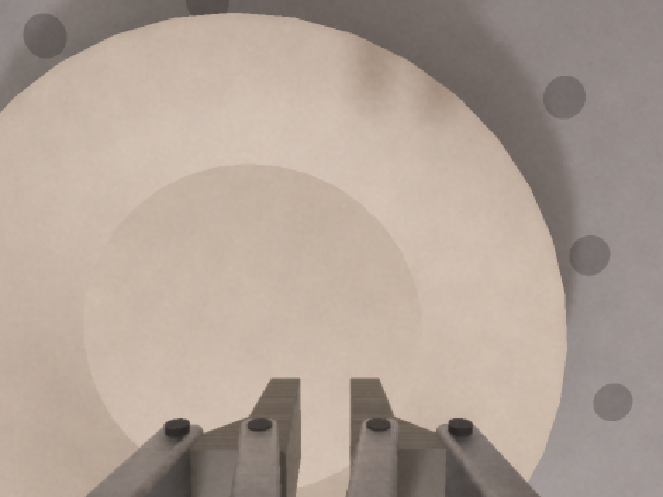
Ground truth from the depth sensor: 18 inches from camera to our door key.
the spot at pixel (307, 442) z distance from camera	9 inches
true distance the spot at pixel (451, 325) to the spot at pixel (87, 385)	5.4 inches
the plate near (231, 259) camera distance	8.7 inches
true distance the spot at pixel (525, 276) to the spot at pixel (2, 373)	7.4 inches
